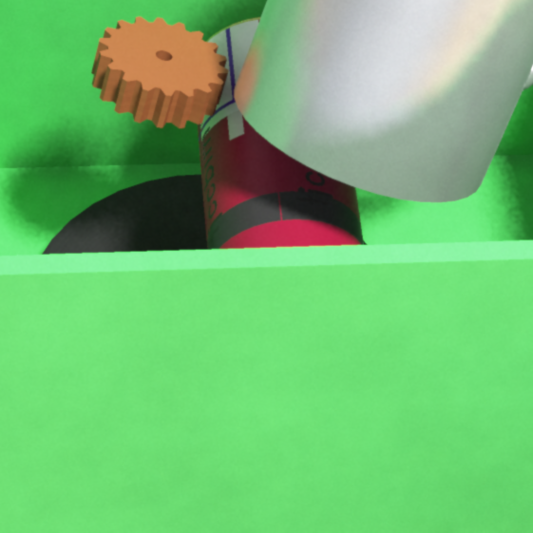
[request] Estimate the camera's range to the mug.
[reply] 23.4 inches
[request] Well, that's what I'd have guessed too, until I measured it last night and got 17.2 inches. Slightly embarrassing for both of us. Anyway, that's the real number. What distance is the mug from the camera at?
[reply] 17.2 inches
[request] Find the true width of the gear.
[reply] 1.3 inches
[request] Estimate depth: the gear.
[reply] 19.3 inches
